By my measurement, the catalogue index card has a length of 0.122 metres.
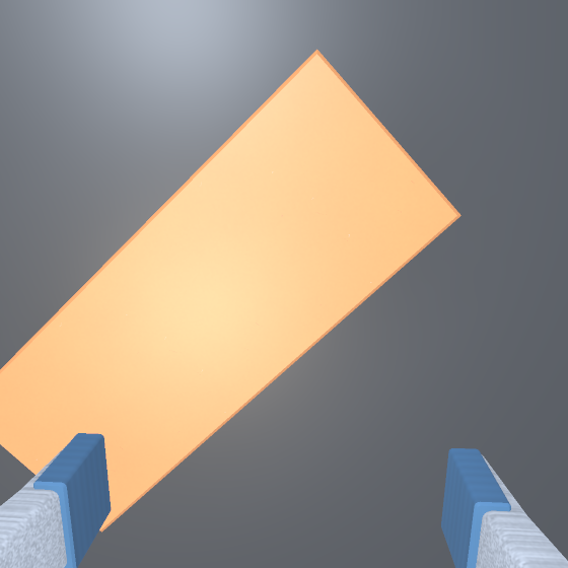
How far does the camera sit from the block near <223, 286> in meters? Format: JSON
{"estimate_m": 0.122}
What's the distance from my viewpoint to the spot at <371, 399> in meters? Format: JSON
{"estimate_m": 0.167}
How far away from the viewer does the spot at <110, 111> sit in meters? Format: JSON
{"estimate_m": 0.148}
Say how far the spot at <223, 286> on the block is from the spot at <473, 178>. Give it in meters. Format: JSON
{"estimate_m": 0.087}
